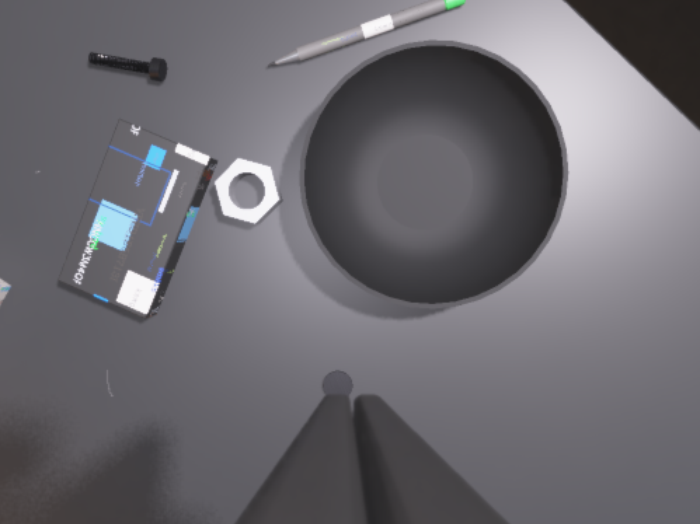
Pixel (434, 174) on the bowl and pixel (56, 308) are 28.5 centimetres apart.
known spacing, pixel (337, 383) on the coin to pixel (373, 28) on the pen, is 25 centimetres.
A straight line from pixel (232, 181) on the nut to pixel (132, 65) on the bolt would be 10.9 centimetres long.
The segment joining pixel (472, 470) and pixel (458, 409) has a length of 4.6 centimetres.
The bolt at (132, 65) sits 43.9 centimetres from the camera.
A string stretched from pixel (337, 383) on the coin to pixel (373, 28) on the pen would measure 25 centimetres.
